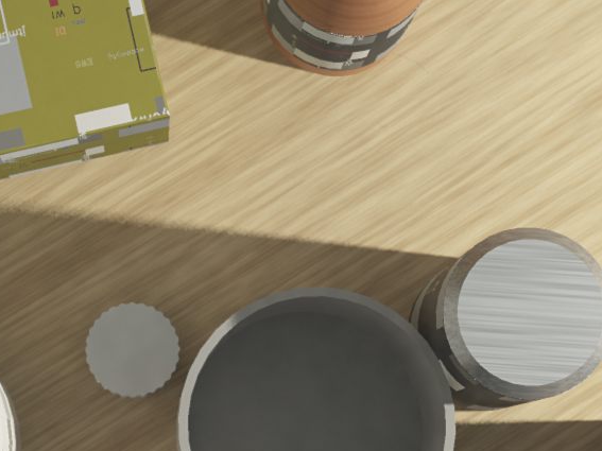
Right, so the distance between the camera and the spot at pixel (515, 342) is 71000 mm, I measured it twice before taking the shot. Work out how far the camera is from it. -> About 896 mm, going by the photo. Is 71000 mm a typo?
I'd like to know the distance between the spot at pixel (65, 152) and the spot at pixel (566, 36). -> 187 mm
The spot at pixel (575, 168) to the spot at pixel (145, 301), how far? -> 159 mm
